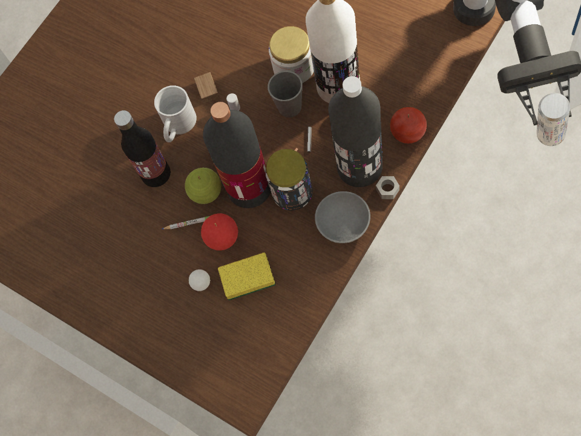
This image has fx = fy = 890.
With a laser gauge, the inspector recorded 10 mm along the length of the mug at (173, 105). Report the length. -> That 10 mm doesn't fit this picture. I'd estimate 10 centimetres.
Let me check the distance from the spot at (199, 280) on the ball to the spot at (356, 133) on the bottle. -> 40 centimetres.
